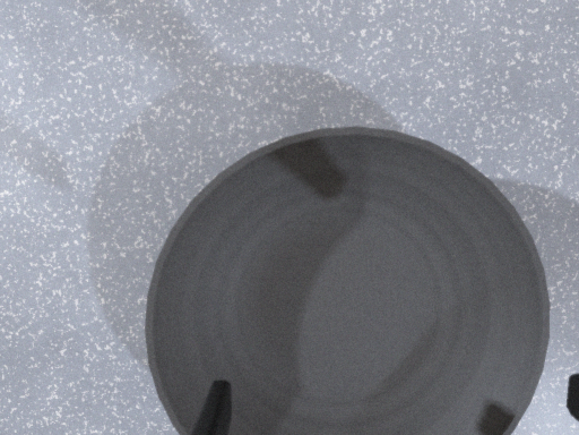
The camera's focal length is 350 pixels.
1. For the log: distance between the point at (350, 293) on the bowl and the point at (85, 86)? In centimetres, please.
16.4 cm
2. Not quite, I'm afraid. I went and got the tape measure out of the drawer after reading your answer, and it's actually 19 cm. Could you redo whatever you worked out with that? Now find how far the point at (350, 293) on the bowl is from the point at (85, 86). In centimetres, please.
The stated value is 19 cm.
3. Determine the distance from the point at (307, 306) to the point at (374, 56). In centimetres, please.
I get 14.7 cm.
